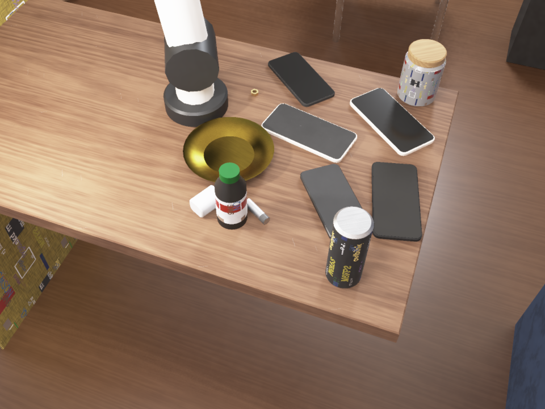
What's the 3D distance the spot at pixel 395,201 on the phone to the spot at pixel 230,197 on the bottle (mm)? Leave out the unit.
275
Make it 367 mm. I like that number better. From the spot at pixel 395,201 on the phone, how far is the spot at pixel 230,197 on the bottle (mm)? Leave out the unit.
275
